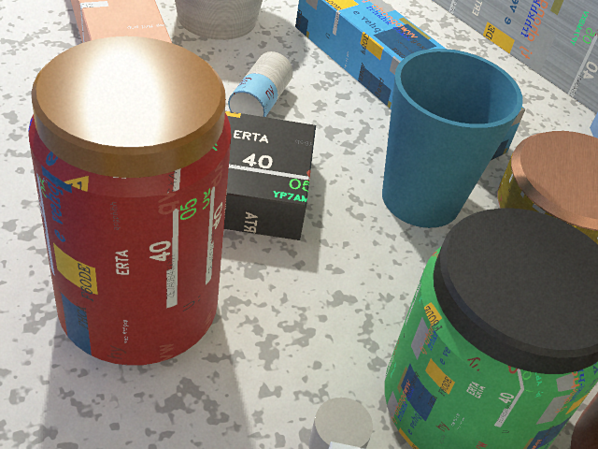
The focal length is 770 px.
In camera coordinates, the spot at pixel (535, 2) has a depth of 564 mm.
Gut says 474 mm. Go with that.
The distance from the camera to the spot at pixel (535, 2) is 564 mm.
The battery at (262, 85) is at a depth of 492 mm.
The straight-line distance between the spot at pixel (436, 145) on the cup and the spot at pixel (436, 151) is 4 mm.
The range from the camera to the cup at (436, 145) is 404 mm.
